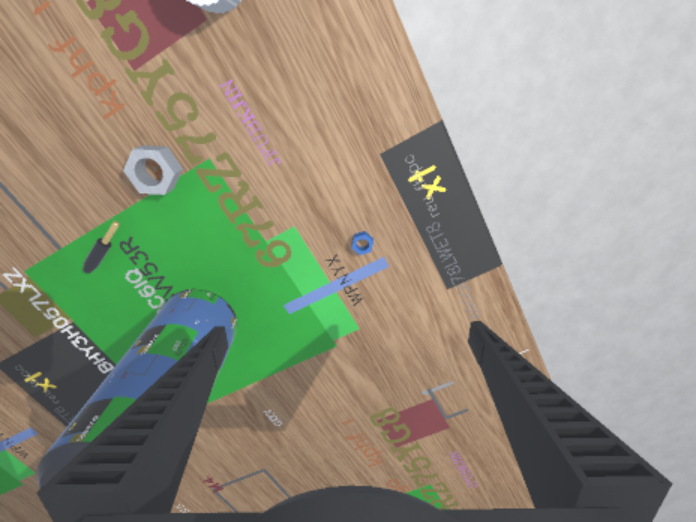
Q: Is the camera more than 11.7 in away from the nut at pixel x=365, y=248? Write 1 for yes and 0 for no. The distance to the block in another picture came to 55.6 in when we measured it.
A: 0.
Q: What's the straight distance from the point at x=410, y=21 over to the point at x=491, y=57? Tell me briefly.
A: 9.2 in
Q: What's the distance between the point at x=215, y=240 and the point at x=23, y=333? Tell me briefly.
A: 6.8 in
